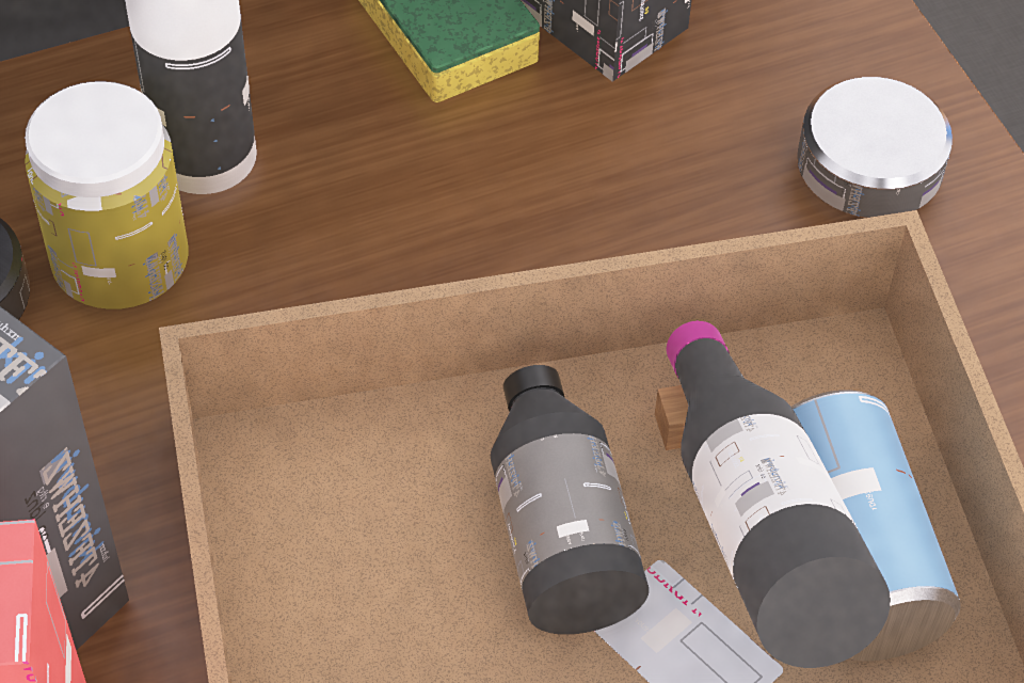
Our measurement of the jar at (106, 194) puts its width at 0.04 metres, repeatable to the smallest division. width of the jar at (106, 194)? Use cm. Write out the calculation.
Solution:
Actual span: about 4.0 cm, as given
No estimate is needed, so the answer is 4.0 cm.
